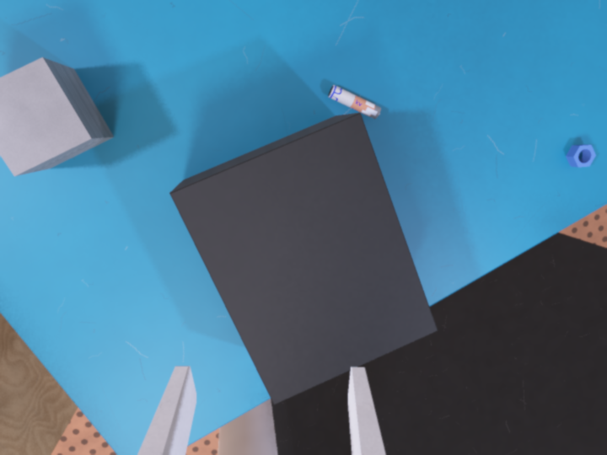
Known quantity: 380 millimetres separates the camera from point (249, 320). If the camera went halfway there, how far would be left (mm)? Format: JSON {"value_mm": 190}
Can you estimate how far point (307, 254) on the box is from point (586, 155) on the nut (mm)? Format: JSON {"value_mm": 345}
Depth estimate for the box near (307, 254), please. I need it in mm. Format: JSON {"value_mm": 375}
